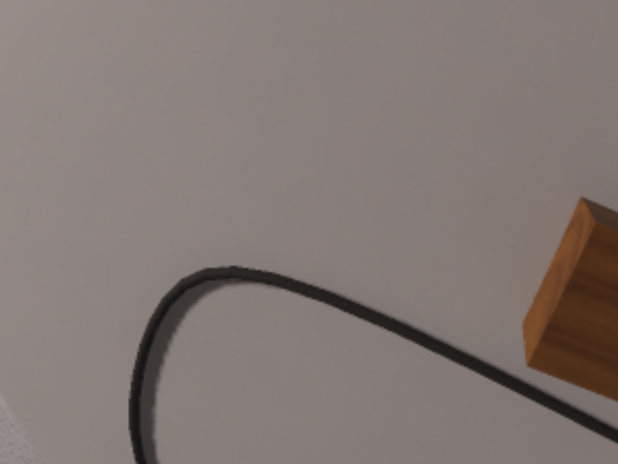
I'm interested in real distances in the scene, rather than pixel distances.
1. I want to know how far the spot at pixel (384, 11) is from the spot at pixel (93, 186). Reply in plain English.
The vector from the spot at pixel (384, 11) to the spot at pixel (93, 186) has a length of 11.9 cm.
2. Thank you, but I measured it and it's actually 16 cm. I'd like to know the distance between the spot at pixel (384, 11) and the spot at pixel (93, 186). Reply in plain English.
The Euclidean distance from the spot at pixel (384, 11) to the spot at pixel (93, 186) measures 16 cm.
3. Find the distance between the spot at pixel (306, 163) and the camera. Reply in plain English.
The range from the camera to the spot at pixel (306, 163) is 29.8 cm.
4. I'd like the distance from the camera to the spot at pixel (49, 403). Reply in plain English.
The distance between the lens and the spot at pixel (49, 403) is 37.3 cm.
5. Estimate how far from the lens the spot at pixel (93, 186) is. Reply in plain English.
The camera sees the spot at pixel (93, 186) at a depth of 32.6 cm.
